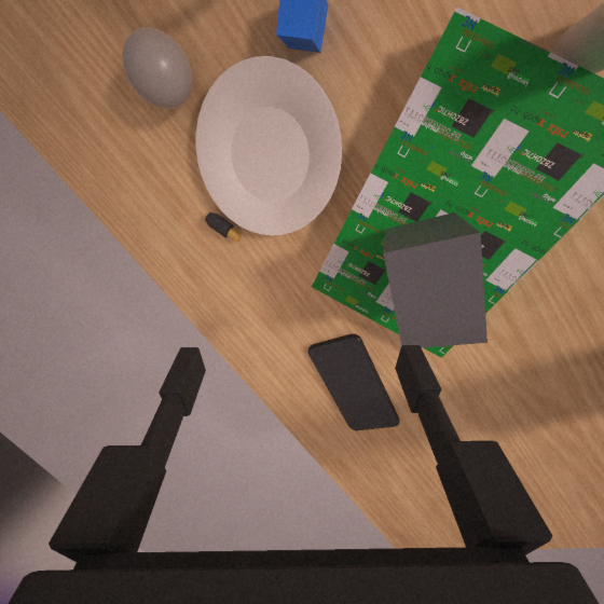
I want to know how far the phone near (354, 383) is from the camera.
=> Approximately 35 cm.
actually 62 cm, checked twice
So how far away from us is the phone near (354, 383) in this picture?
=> 62 cm.
